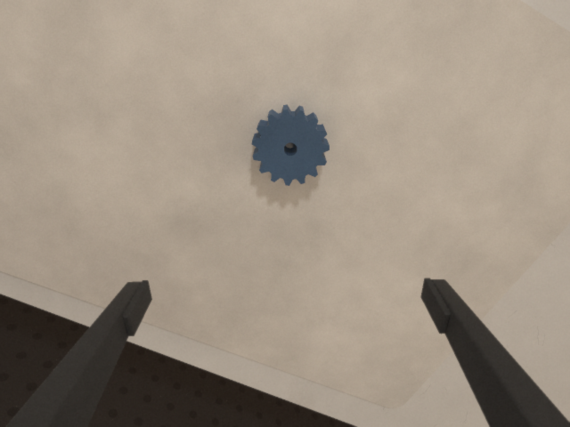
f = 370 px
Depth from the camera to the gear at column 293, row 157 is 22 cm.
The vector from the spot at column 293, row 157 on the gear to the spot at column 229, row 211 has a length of 6.3 cm.
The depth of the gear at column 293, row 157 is 22 cm.
